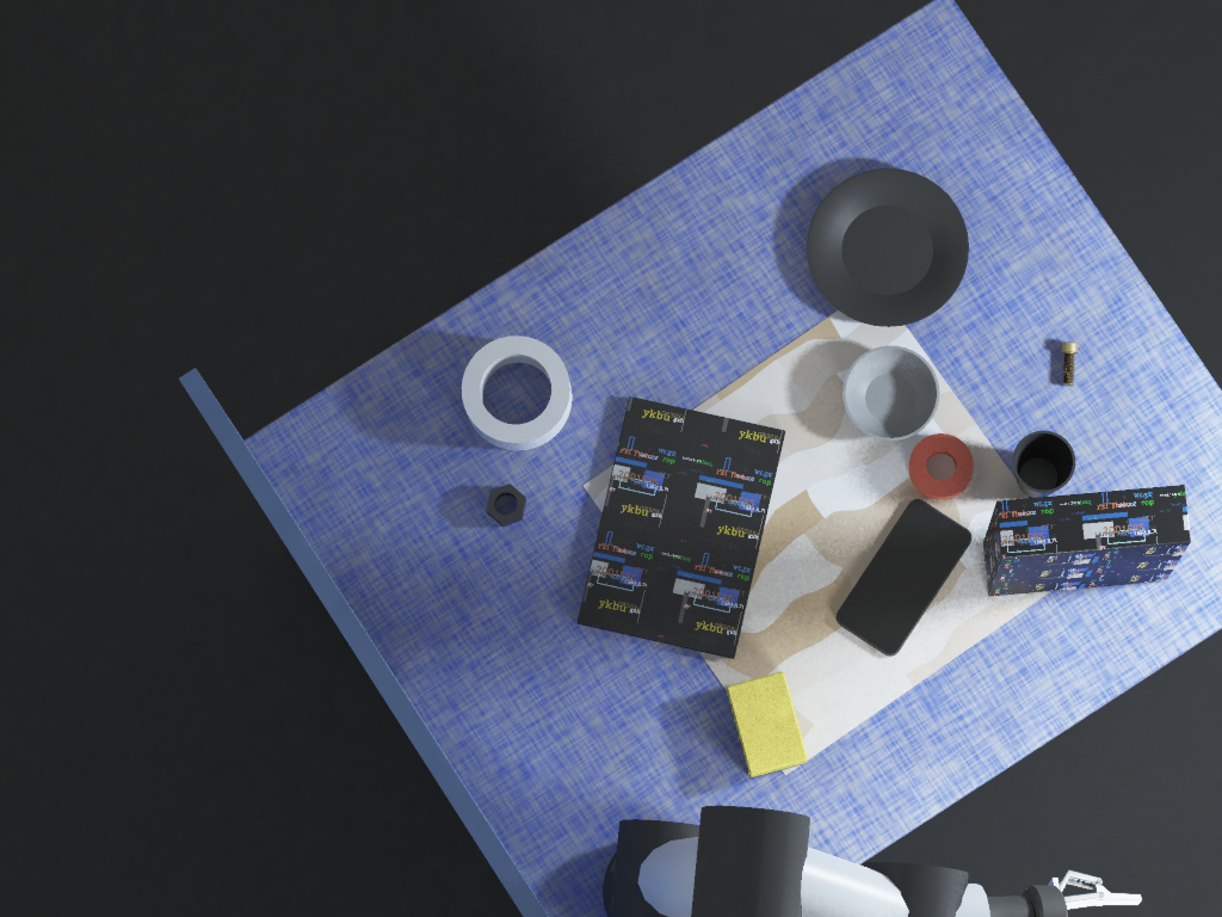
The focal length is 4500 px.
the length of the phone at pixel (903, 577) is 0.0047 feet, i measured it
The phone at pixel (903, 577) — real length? About 0.5 feet, going by the photo. Is 0.0047 feet a typo?
